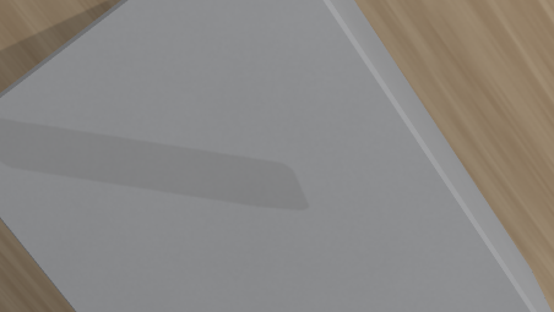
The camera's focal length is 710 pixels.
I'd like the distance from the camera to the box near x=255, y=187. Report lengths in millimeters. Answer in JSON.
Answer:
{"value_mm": 123}
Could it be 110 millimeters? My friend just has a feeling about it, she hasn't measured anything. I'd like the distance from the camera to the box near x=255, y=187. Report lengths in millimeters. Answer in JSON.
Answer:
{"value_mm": 123}
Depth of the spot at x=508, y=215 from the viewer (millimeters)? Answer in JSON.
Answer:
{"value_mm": 175}
